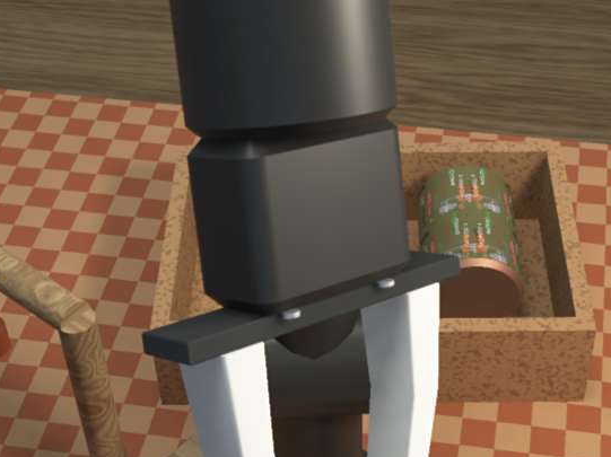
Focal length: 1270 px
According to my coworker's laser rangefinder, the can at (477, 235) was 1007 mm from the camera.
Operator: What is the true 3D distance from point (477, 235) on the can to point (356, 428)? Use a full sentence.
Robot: A straight line from point (477, 235) on the can to point (356, 428) would be 253 mm long.
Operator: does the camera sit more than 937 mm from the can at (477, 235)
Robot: Yep.
